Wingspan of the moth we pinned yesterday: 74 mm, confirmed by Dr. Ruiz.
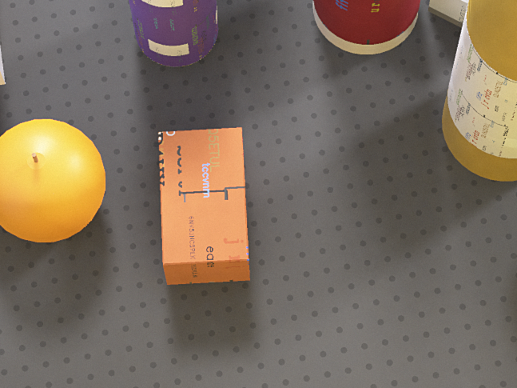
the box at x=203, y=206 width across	50 mm
